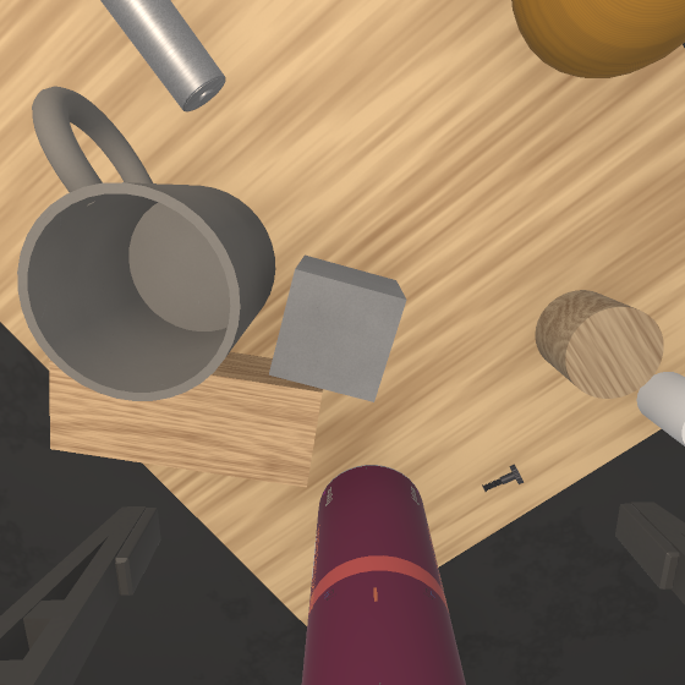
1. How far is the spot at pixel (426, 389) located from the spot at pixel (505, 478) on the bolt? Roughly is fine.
Close to 6 cm.
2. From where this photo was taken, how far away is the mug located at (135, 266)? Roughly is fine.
It's 22 cm away.
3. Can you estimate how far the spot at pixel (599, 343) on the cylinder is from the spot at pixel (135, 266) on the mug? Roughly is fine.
20 cm
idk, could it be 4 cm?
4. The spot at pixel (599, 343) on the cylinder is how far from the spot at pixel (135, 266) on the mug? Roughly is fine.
Roughly 20 cm in a straight line.
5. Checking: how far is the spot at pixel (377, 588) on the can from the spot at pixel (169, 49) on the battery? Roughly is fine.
Approximately 20 cm.
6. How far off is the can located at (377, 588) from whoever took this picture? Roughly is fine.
The camera is 17 cm from the can located at (377, 588).
